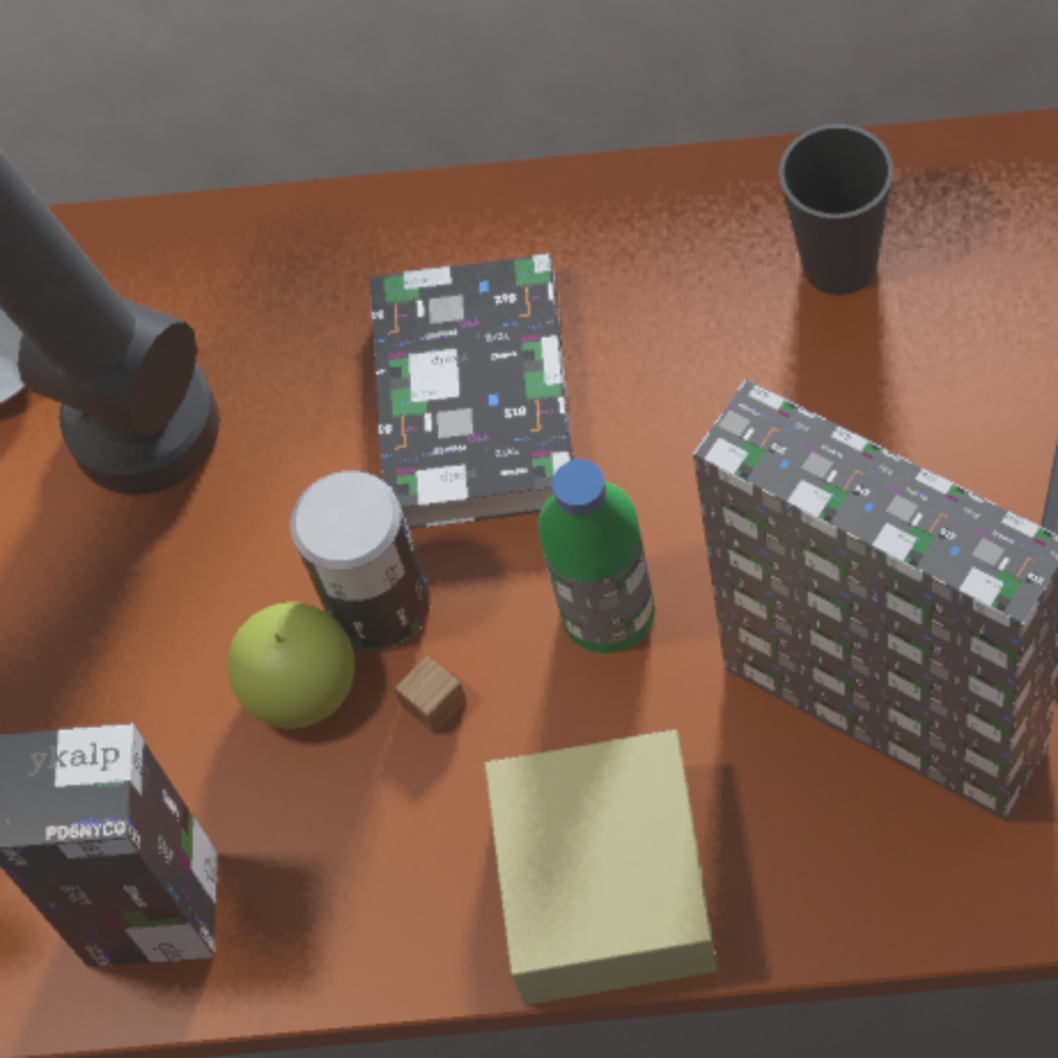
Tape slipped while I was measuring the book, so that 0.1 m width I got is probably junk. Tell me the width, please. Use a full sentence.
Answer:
In reality, the book is 0.12 m wide.
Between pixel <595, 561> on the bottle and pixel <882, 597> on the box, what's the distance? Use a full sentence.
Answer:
The segment joining pixel <595, 561> on the bottle and pixel <882, 597> on the box has a length of 0.21 m.
